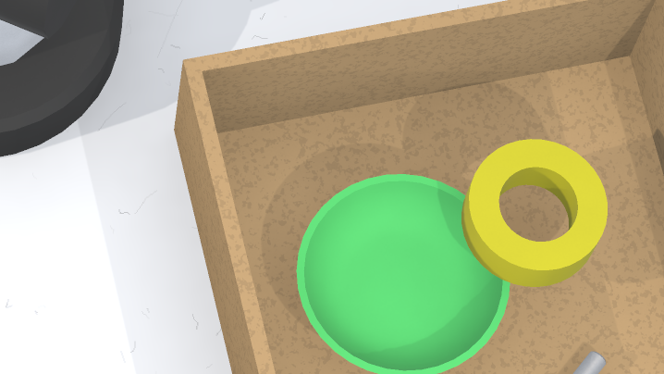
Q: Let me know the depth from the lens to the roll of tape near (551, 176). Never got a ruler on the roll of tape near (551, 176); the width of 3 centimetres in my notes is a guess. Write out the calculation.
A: Actual span: about 5.5 cm
Opposite edges: (472, 181), (596, 244)
Span in the image = sqrt((596 - 472)^2 + (244 - 181)^2) = 139 px
Focal length: about 3290 px
Distance = focal length * actual span / span in the image = 3290 * 5.5 / 139 = 130.2 cm
